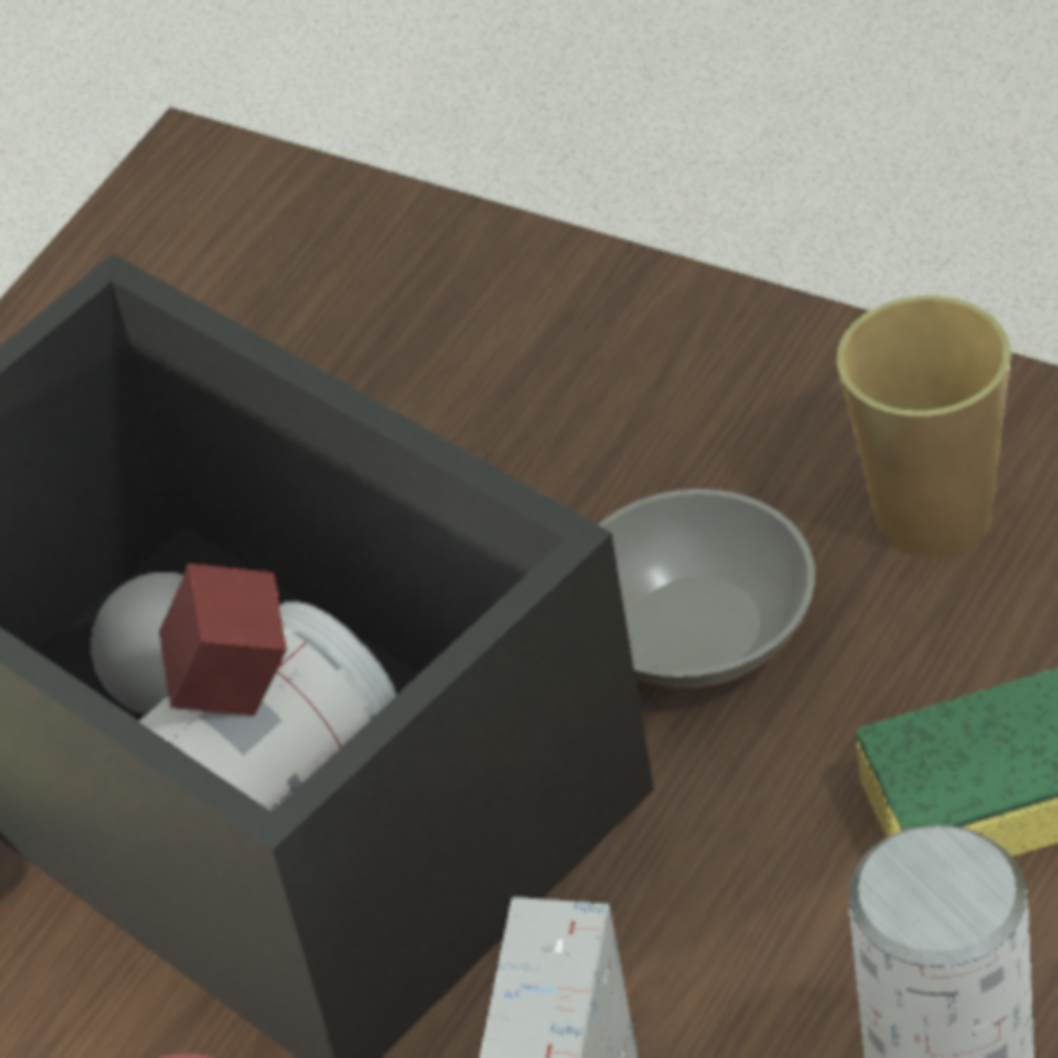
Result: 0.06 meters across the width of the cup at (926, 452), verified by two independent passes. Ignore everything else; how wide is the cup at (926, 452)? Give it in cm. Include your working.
Physical size ≈ 6.0 cm, as given
So the width is 6.0 cm.
